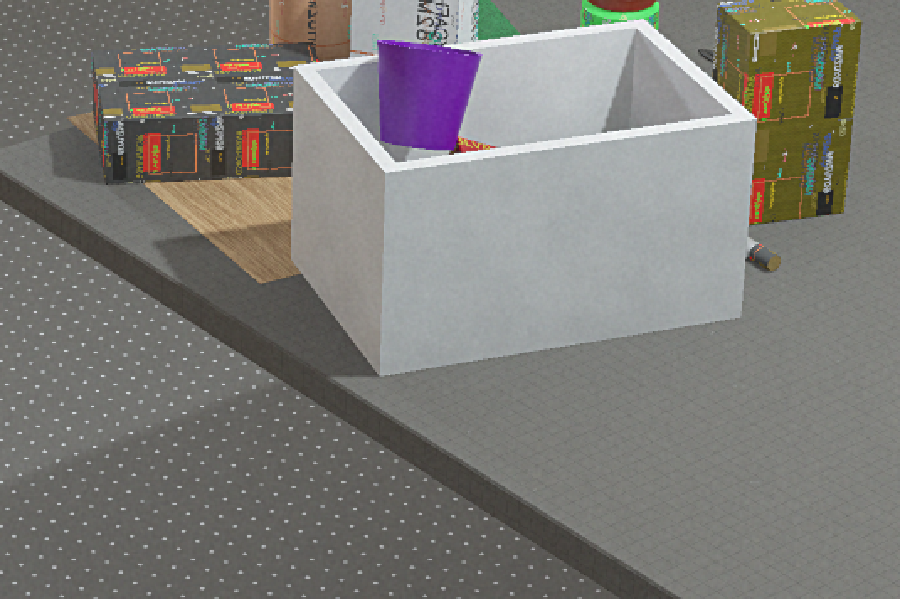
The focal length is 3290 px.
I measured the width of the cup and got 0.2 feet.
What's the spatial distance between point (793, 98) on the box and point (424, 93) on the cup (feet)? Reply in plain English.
I get 1 foot.
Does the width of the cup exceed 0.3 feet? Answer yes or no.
No
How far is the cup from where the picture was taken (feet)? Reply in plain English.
That's 7.3 feet.
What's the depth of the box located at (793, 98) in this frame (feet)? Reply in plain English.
The camera is 7.8 feet from the box located at (793, 98).
